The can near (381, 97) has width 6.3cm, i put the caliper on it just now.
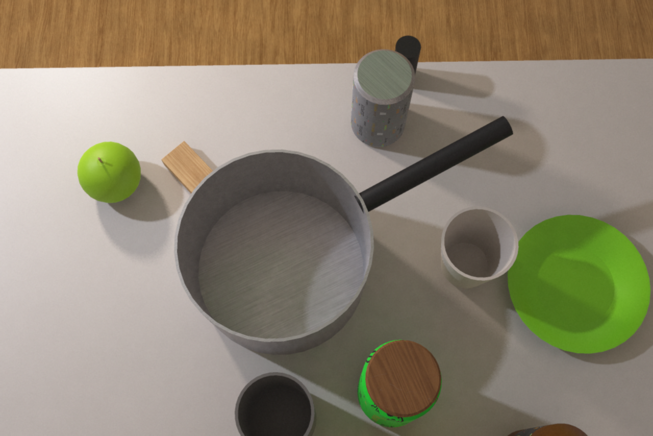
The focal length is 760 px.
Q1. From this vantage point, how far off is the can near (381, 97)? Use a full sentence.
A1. Along the camera's viewing axis, the can near (381, 97) is 80.2cm out.

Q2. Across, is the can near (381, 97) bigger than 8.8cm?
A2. no

